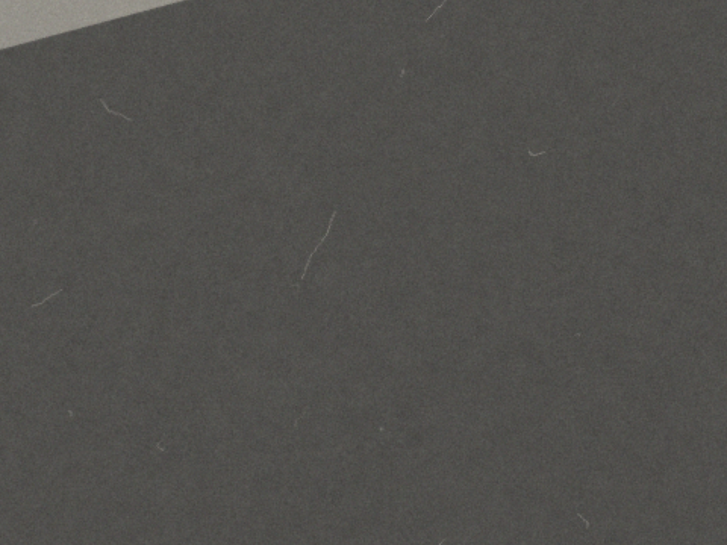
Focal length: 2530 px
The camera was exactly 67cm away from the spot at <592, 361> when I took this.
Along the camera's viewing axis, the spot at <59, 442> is 60cm out.
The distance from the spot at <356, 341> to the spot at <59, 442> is 8cm.
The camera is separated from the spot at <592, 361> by 67cm.
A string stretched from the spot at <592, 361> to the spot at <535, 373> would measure 2cm.
